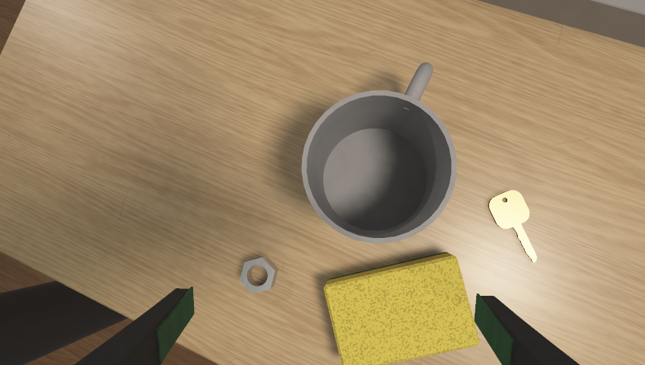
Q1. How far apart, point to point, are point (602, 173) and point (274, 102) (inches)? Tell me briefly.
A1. Close to 10.4 inches.

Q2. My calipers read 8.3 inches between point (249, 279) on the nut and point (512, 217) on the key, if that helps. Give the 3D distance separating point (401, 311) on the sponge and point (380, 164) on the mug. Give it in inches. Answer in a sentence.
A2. I get 4.4 inches.

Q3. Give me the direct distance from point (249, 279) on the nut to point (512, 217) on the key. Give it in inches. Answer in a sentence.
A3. I get 8.3 inches.

